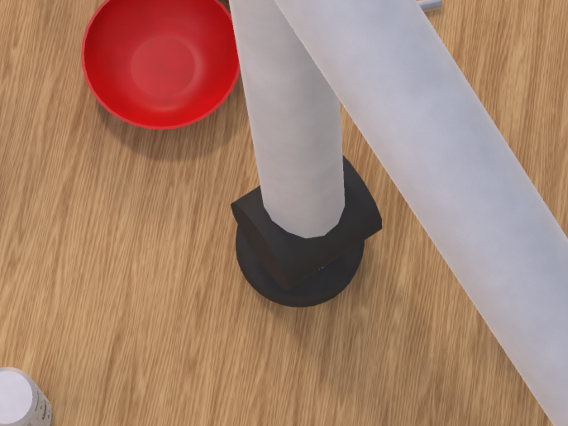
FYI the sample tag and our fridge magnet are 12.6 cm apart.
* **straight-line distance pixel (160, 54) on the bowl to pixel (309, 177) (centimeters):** 35.9
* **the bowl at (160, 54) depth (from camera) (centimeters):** 146.7
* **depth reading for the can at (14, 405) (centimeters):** 124.2
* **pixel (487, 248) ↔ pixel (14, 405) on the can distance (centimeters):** 51.1
